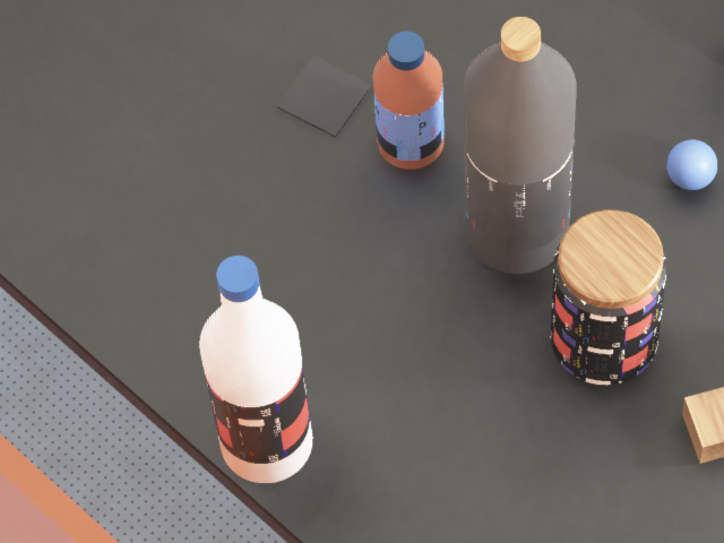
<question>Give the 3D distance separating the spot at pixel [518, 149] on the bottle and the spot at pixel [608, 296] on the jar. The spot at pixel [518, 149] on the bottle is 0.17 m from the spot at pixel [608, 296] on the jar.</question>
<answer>It's 0.17 m.</answer>
